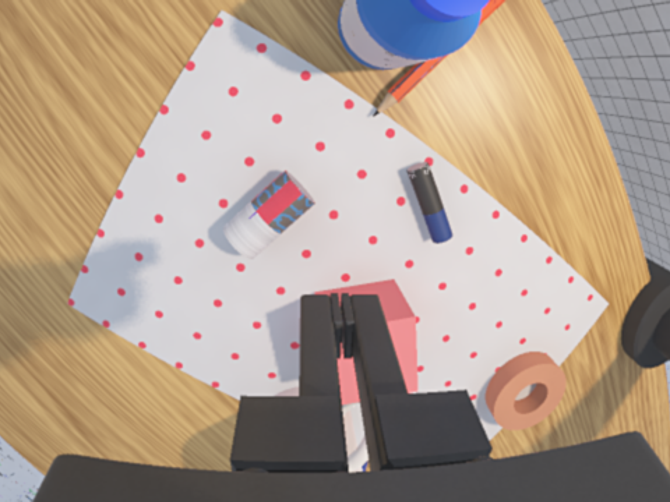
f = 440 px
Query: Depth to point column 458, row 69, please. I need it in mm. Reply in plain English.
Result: Somewhere near 248 mm.
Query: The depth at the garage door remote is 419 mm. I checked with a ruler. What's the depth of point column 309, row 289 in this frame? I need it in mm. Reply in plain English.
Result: 284 mm from the camera.
